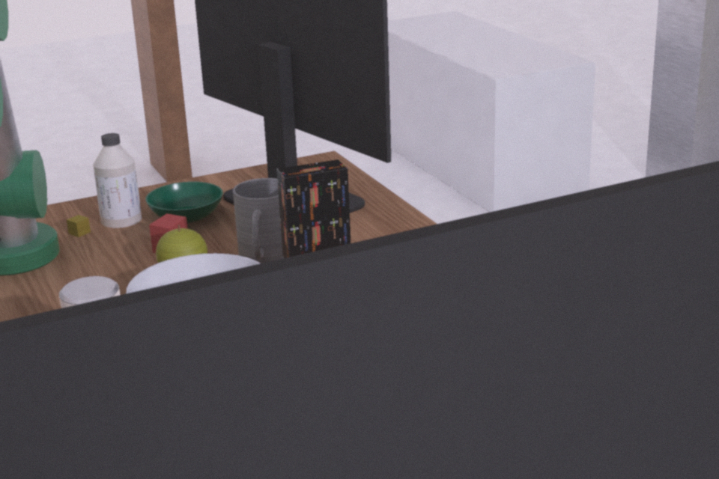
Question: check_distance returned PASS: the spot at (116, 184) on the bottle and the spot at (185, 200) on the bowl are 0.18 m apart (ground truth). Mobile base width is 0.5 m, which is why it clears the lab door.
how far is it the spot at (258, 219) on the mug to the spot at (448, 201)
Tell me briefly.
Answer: Straight line: 2.48 m.

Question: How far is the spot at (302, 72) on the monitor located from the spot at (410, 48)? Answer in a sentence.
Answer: It comes to 2.51 m.

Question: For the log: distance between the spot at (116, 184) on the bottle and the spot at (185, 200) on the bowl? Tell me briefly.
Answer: 0.18 m

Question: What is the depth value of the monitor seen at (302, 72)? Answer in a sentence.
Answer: It's 2.25 m away.

